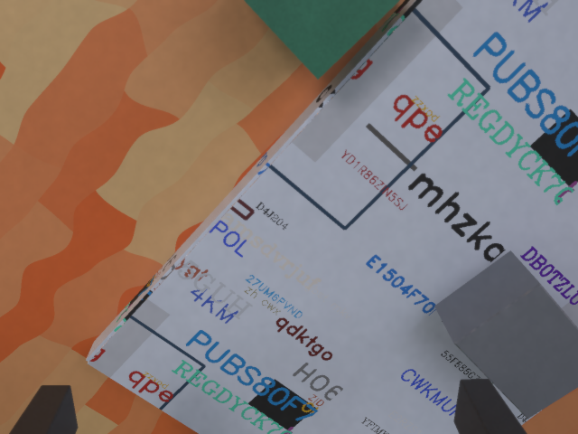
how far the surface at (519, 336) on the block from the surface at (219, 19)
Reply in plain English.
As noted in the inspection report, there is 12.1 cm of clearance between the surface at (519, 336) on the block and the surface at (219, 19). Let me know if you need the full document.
I get 12.1 cm.
